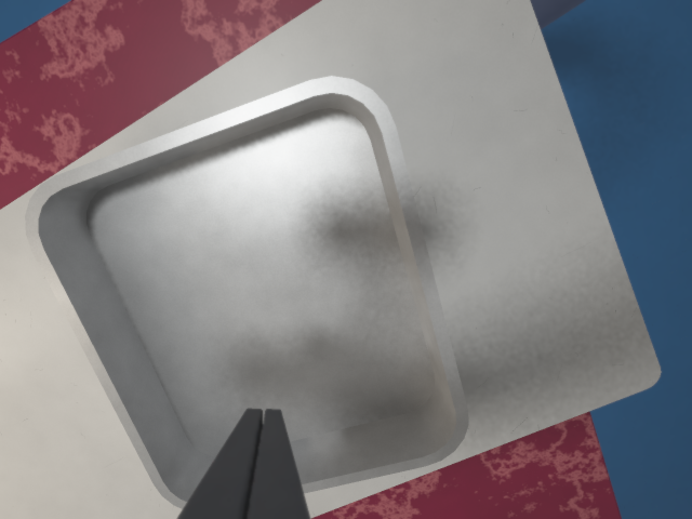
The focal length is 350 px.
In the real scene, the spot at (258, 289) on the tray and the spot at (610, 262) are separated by 200 millimetres, point to point.
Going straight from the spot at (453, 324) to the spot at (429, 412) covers 55 millimetres.
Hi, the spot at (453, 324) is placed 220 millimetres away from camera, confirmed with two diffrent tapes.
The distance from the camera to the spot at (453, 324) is 220 millimetres.
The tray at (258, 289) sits 202 millimetres from the camera.
